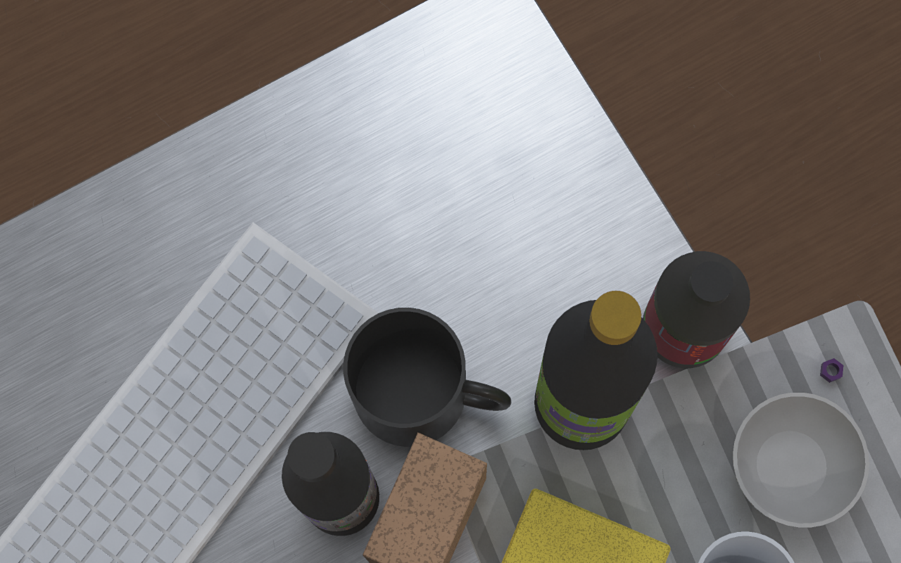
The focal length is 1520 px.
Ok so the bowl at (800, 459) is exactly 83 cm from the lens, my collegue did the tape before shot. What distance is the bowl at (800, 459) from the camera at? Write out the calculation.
Distance from the camera ~ 83.0 cm (given)
Answer: 83.0 cm
